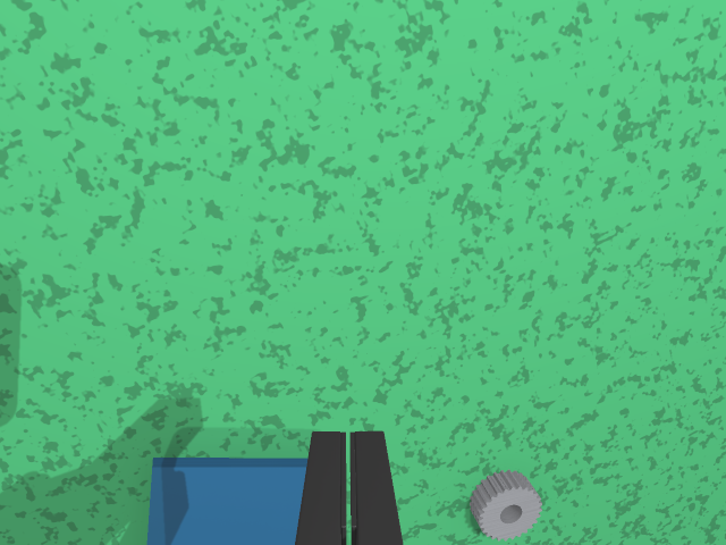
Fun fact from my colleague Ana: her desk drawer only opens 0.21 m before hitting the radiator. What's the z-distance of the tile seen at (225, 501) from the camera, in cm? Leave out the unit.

27.6

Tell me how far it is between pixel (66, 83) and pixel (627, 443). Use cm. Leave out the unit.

28.4

